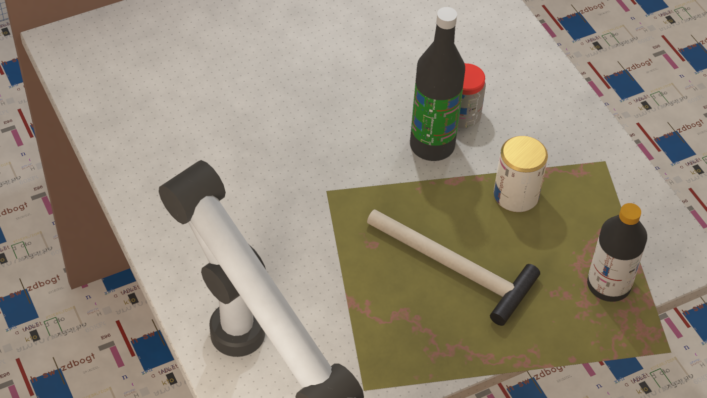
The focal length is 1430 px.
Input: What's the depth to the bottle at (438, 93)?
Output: 2.22 m
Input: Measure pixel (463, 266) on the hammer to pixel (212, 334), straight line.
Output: 0.4 m
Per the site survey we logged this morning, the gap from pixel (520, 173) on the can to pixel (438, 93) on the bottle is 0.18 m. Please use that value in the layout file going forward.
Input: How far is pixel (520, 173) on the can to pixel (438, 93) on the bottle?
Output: 0.18 m
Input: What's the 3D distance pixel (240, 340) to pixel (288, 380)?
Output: 0.09 m
